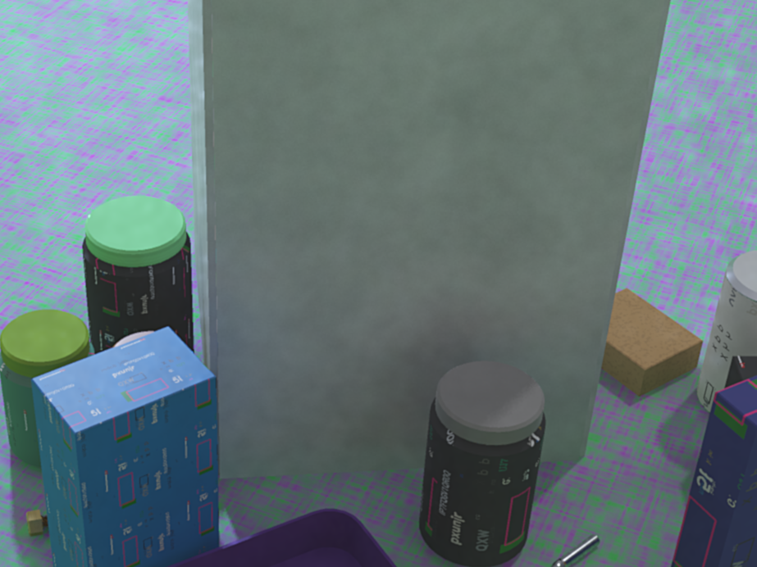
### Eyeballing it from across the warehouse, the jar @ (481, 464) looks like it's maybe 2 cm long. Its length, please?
Approximately 14 cm.

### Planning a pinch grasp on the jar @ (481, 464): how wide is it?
Approximately 7 cm.

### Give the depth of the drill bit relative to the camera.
Approximately 101 cm.

